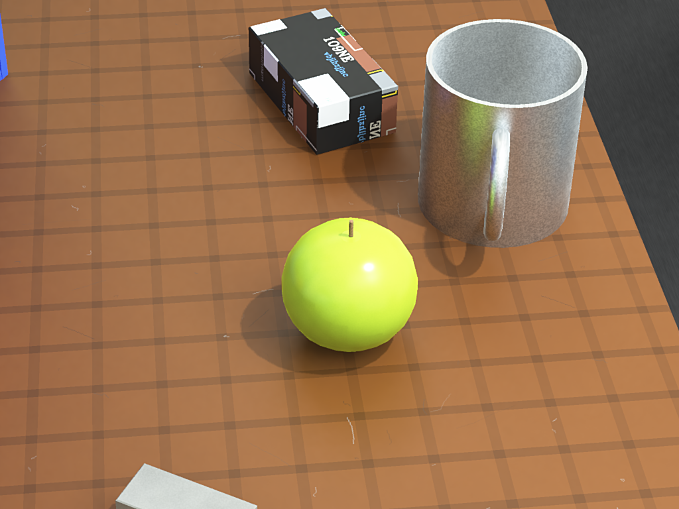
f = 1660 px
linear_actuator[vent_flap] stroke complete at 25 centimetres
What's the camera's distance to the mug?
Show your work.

Real size ≈ 13.5 cm
Edges: (486, 246), (511, 20)
Size in the image = √((511 − 486)² + (246 − 20)²) = 227 px
Distance from the camera = focal length × real size / size in the image = 1660 × 13.5 / 227 = 98.7 cm
